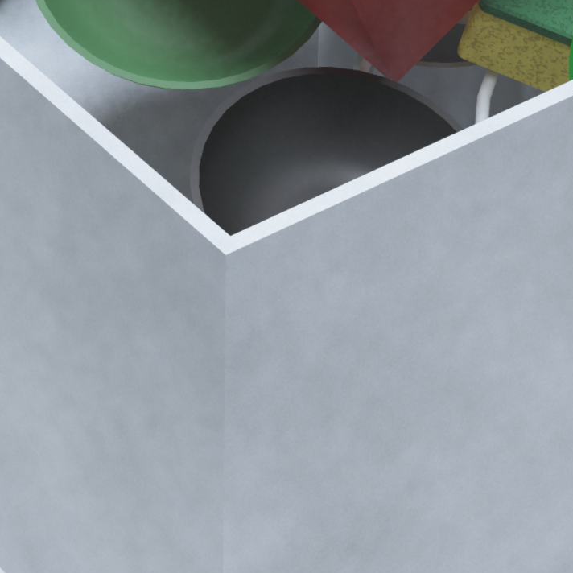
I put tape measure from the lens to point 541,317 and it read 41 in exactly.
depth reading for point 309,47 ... 54.2 in
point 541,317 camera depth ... 41 in
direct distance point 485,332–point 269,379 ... 3.3 in
